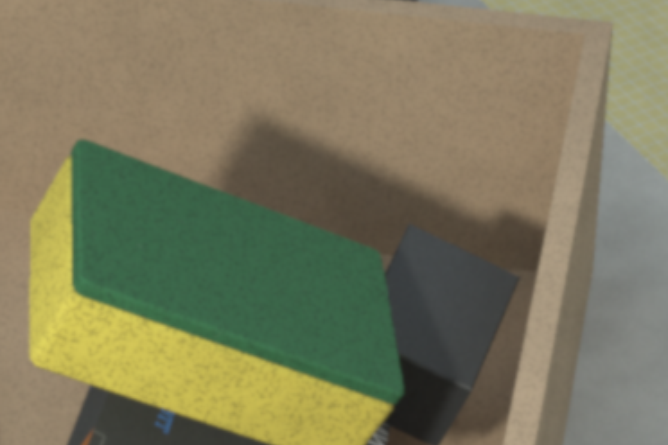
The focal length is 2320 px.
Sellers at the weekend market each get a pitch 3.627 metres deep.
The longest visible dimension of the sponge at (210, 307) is 0.121 metres.
